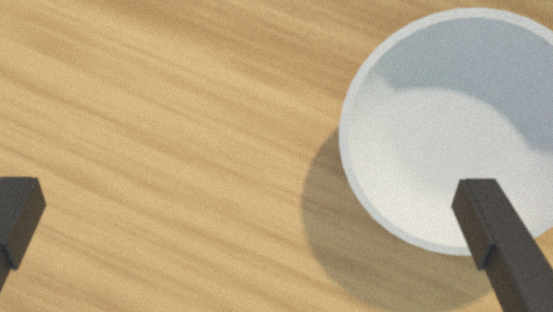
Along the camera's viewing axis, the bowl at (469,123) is 0.187 m out.
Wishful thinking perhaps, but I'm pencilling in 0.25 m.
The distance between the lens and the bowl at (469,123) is 0.187 m.
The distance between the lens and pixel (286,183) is 0.205 m.
